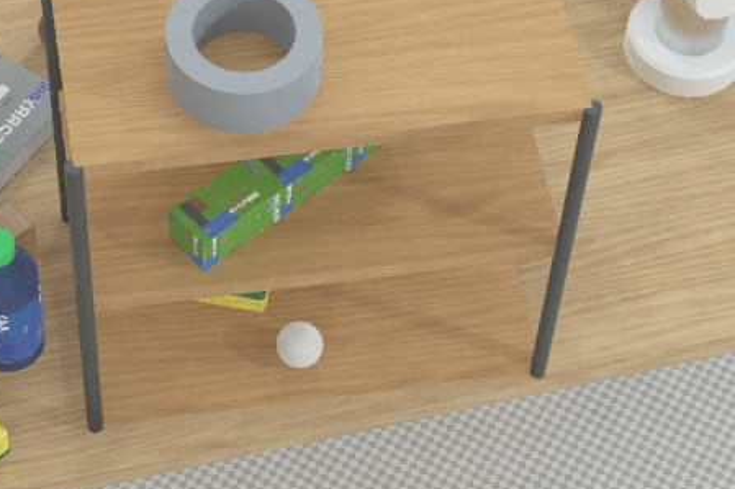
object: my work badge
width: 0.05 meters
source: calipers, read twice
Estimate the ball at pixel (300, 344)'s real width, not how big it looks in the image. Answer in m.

Approximately 0.04 meters.

